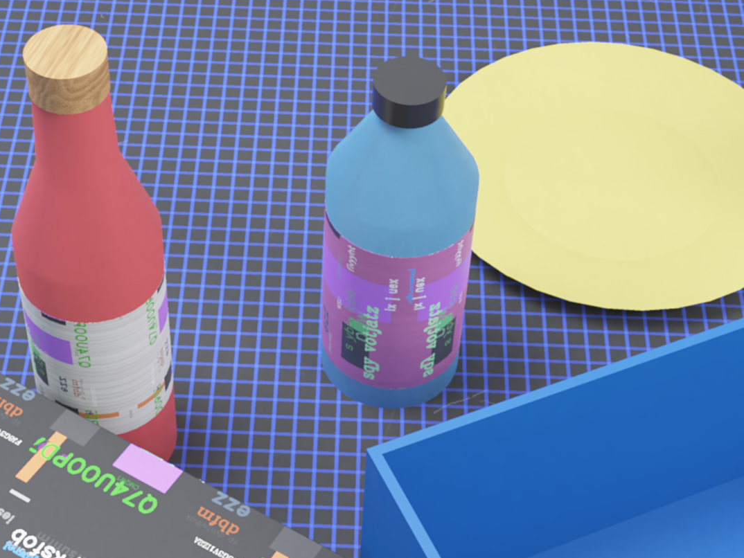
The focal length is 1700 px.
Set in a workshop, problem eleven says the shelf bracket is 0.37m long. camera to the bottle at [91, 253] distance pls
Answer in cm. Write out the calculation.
Actual span ~ 5.8 cm
Edge pixels: (13, 251), (162, 239)
Span in pixels = sqrt((162 - 13)**2 + (251 - 239)**2) = 149 px
Distance = focal length * actual span / span in pixels = 1700 * 5.8 / 149 = 66.2 cm
